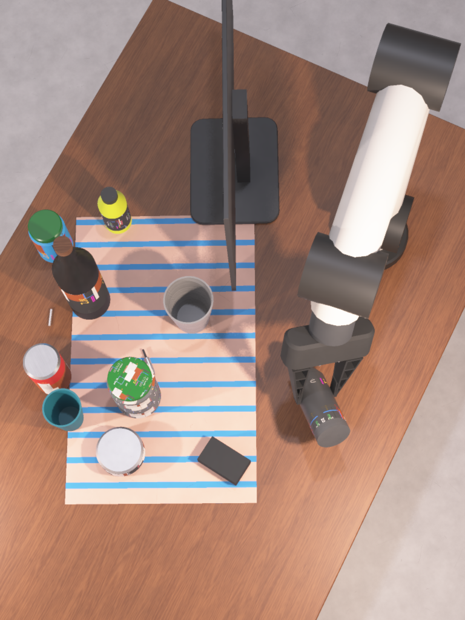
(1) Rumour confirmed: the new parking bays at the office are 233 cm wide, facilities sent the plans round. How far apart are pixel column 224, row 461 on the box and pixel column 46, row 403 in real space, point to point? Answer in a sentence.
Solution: Measured point to point, pixel column 224, row 461 on the box and pixel column 46, row 403 are 33 cm apart.
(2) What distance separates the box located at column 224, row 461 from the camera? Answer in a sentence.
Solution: The range from the camera to the box located at column 224, row 461 is 206 cm.
